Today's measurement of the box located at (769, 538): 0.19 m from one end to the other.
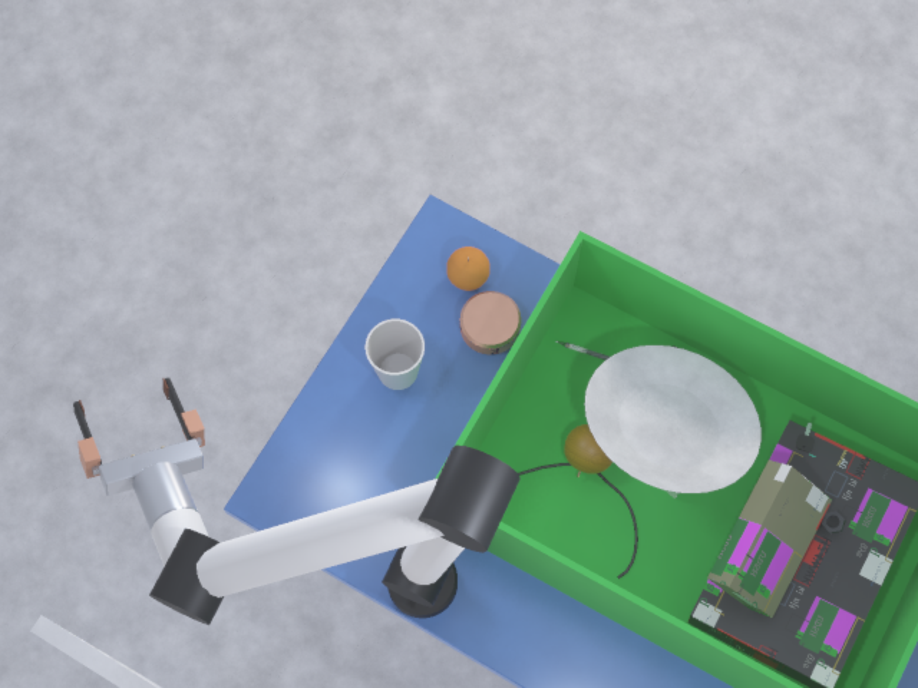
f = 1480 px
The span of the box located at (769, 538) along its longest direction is 0.19 m.
